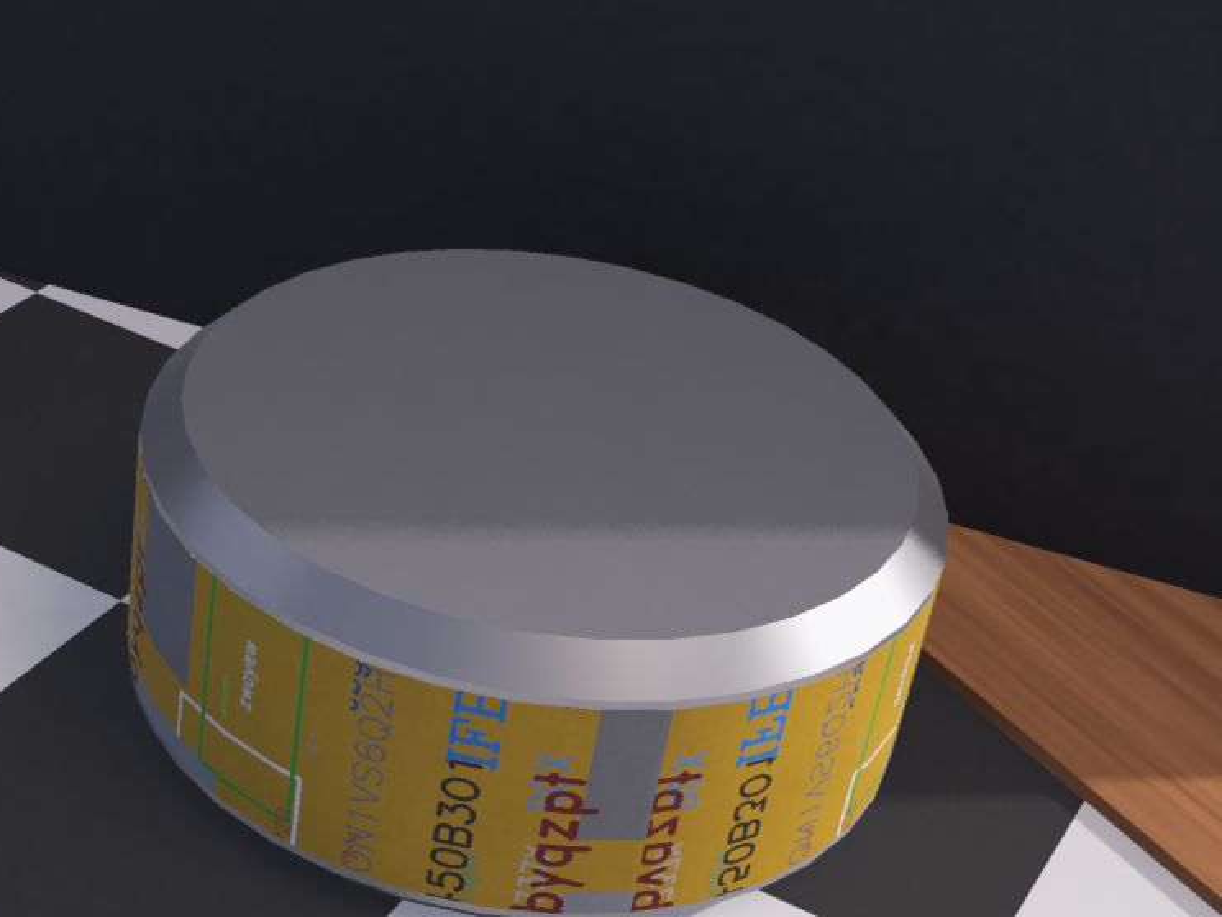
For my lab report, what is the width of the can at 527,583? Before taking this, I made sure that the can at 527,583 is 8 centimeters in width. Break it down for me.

Physical size ≈ 8.0 cm (given)
There's nothing to calculate: the width is 8.0 cm.
